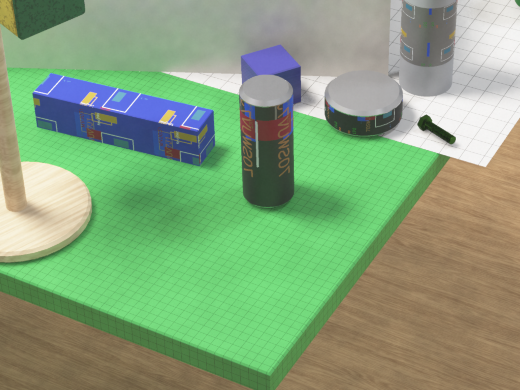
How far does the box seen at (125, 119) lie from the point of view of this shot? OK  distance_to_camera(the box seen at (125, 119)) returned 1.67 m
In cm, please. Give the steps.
Distance: about 167.0 cm (your figure)
There's nothing to calculate: the depth is 167.0 cm.
